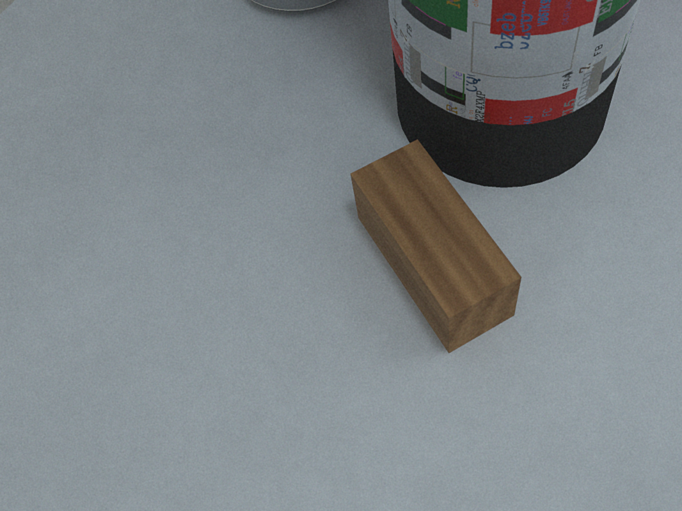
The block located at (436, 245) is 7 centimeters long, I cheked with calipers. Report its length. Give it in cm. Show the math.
Real span = 7.0 cm (from the question)
No estimate is needed, so the answer is 7.0 cm.
